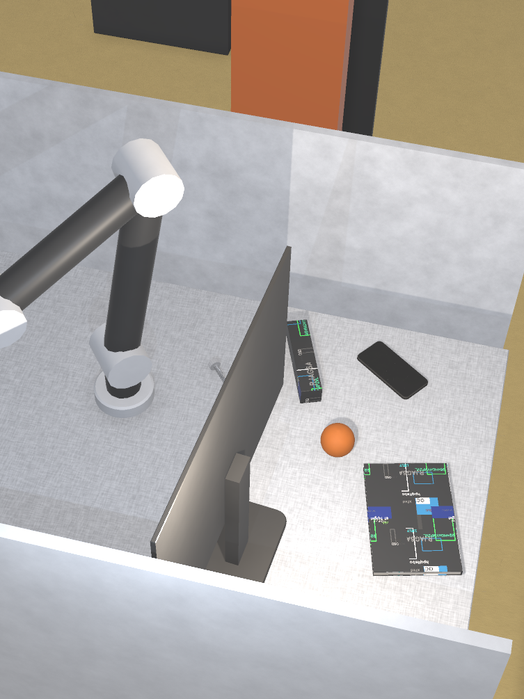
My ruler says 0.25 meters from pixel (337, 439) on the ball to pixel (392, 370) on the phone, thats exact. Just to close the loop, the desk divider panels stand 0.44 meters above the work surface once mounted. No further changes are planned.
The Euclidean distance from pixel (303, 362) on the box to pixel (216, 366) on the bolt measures 0.18 meters.
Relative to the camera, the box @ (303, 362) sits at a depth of 2.43 meters.
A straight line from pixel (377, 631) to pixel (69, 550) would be 0.41 meters long.
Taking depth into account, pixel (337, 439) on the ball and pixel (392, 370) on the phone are 0.25 meters apart.
